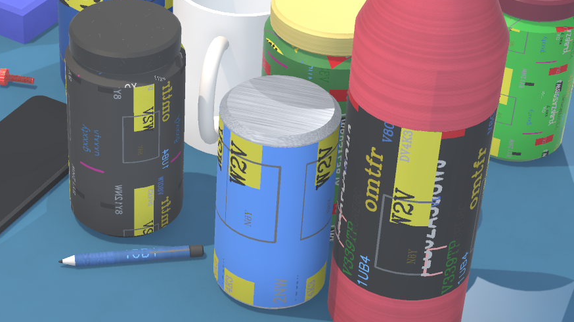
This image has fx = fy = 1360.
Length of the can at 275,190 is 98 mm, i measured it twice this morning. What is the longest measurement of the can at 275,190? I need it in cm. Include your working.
True size = 9.8 cm (given)
There's nothing to calculate: the length is 9.8 cm.
